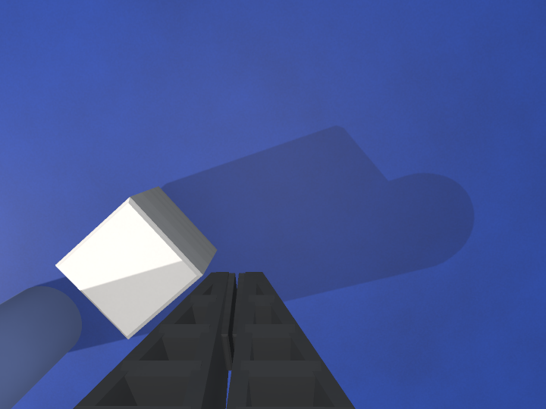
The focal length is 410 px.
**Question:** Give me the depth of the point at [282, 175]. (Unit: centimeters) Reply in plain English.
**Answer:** That's 15.8 cm.

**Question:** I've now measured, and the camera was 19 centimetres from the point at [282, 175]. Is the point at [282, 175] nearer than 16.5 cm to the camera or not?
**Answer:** No

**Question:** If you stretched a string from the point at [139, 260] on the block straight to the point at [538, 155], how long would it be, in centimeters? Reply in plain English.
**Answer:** 18 cm

